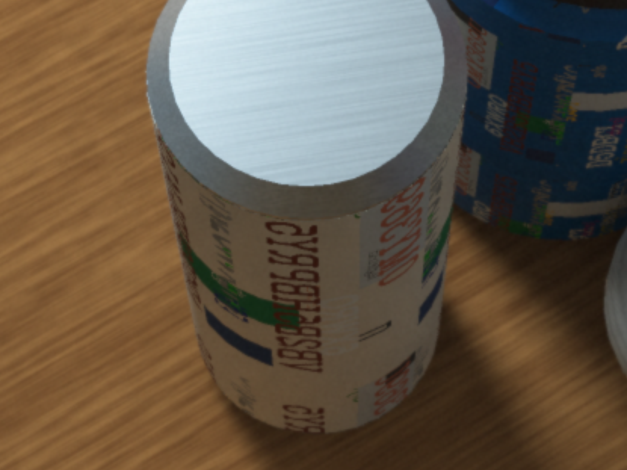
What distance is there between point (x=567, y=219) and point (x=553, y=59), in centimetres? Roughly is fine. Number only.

8

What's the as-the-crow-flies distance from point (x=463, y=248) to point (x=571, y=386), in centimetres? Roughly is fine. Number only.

4

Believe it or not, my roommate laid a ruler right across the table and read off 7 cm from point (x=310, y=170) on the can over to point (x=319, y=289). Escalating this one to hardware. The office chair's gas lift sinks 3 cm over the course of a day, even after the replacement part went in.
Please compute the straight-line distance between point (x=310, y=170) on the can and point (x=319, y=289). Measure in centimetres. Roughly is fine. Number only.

7

